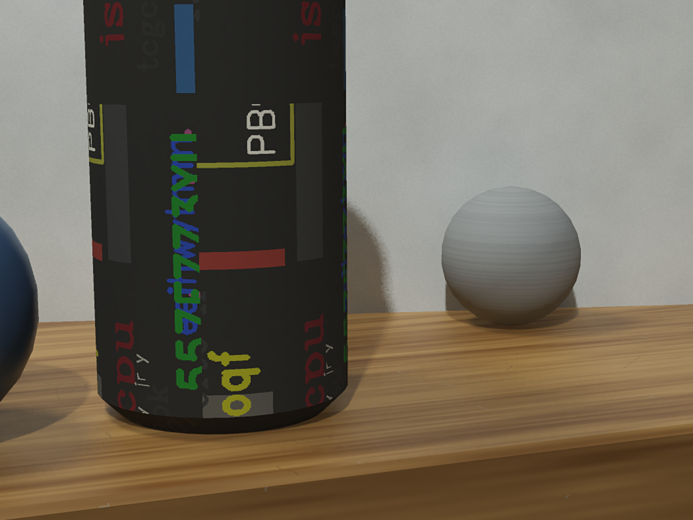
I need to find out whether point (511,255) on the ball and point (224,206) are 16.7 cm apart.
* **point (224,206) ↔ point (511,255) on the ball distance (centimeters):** 14.9
